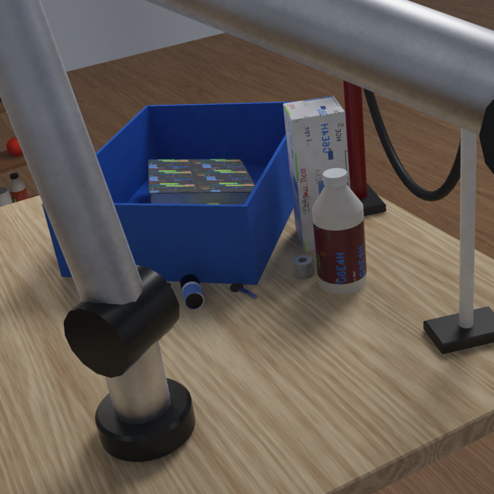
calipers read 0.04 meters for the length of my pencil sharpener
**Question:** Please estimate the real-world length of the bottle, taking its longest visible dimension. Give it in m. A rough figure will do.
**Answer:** About 0.17 meters

